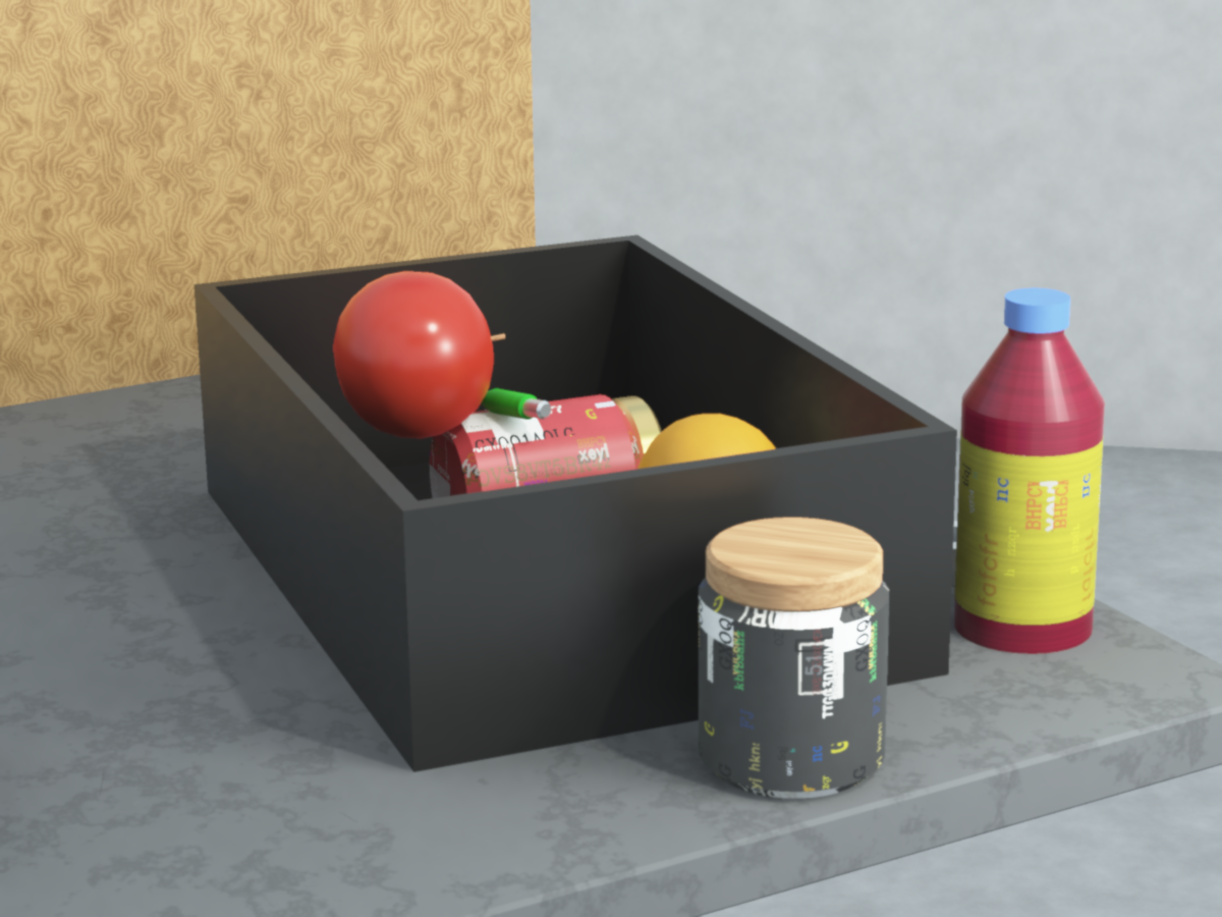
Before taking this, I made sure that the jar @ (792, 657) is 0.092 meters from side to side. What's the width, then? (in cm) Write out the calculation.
Physical size ≈ 9.2 cm (as stated)
No estimate is needed, so the answer is 9.2 cm.
